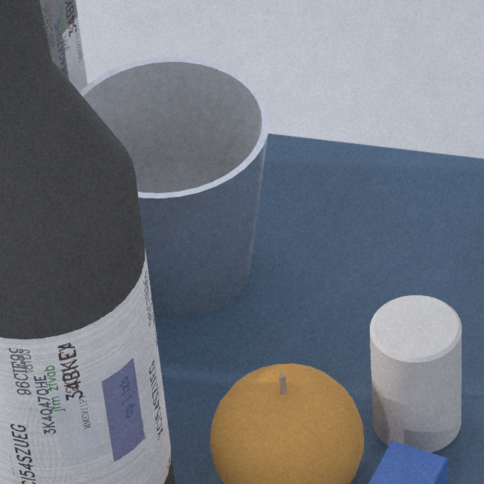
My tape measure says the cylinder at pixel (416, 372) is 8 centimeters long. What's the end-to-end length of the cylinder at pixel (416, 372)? I'll go with the given 8 centimeters.
